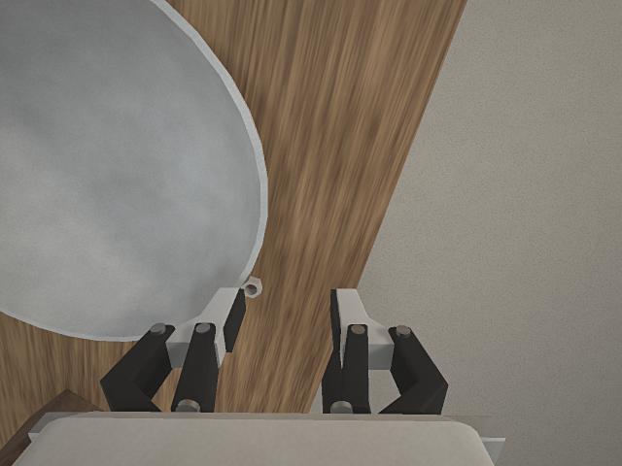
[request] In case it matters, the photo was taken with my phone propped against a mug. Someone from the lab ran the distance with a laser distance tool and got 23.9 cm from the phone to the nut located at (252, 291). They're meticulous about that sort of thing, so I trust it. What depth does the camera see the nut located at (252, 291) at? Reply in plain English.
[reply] The nut located at (252, 291) sits 23.9 cm from the camera.
